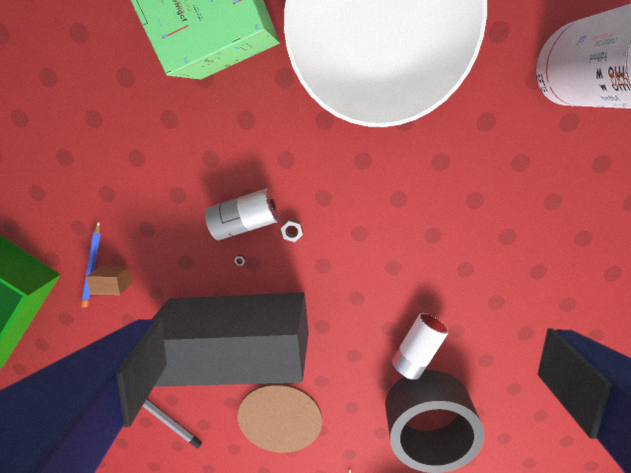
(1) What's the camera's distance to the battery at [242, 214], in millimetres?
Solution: Estimated at 365mm.
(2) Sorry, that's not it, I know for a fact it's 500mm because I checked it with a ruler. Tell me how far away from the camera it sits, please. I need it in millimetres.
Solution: The answer is 500mm.
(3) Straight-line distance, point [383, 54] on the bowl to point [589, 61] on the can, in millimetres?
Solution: Straight line: 205mm.
